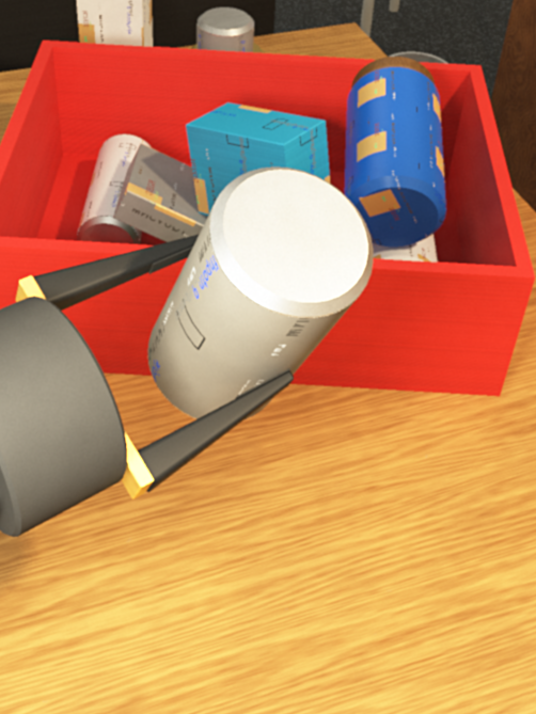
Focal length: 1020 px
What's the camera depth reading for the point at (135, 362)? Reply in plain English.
The range from the camera to the point at (135, 362) is 780 mm.
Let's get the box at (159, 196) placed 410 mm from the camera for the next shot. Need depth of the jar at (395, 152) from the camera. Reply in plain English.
The depth of the jar at (395, 152) is 760 mm.
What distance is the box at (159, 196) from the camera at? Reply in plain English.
Measured from the camera, the box at (159, 196) is 817 mm away.
